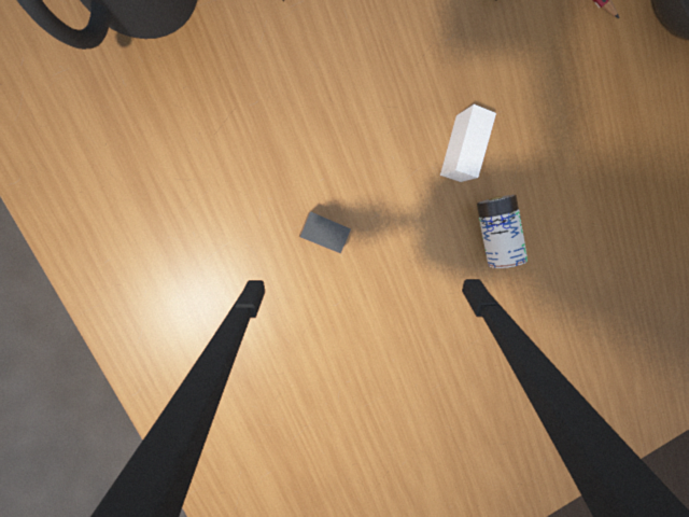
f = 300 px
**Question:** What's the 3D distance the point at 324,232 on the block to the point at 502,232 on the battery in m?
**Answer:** 0.16

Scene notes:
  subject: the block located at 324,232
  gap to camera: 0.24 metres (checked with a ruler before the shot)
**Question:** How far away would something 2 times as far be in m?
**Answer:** 0.48

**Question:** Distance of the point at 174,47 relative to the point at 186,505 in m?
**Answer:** 0.37

